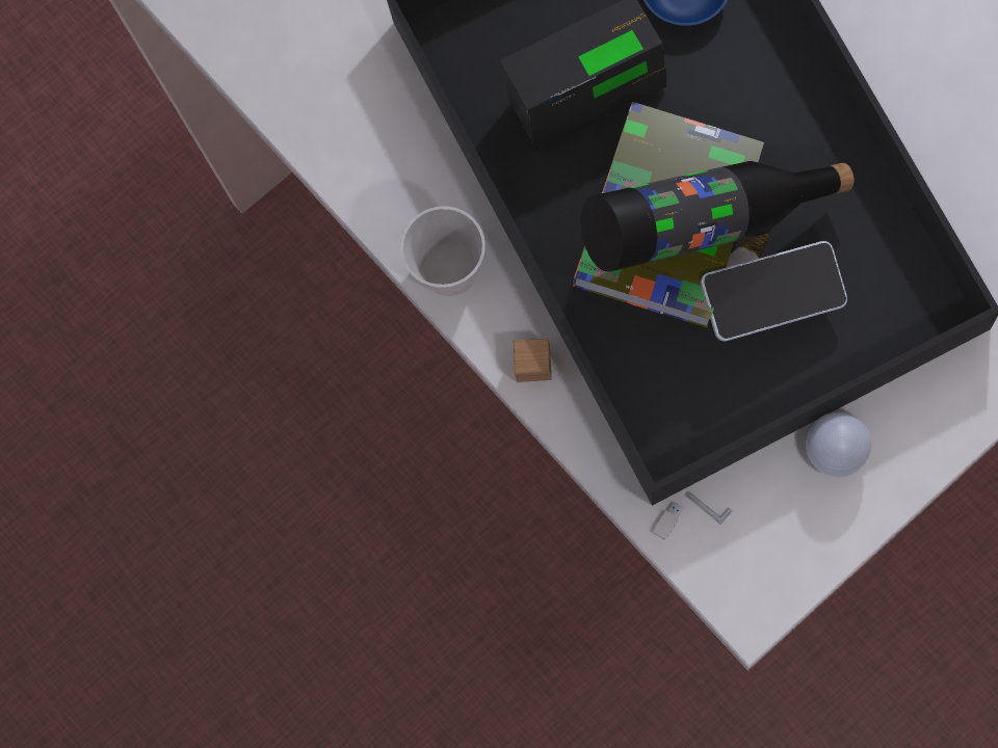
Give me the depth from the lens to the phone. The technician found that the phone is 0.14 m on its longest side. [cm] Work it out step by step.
True size = 14.0 cm (as stated)
Edge pixels: (711, 308), (839, 271)
Apparent size = √((839 − 711)² + (308 − 271)²) = 133 px
Focal length ≈ 2240 px
Depth = focal length × true size ÷ apparent size = 2240 × 14.0 ÷ 133 = 235.8 cm
